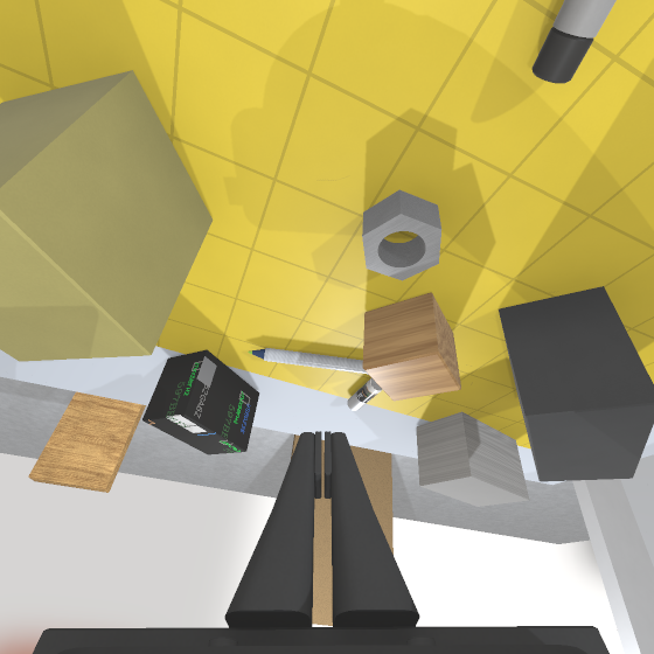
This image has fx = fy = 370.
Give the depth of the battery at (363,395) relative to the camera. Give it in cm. Roughly 33.7 centimeters
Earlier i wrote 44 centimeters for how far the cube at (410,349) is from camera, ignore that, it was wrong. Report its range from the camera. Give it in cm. Roughly 22.1 centimeters
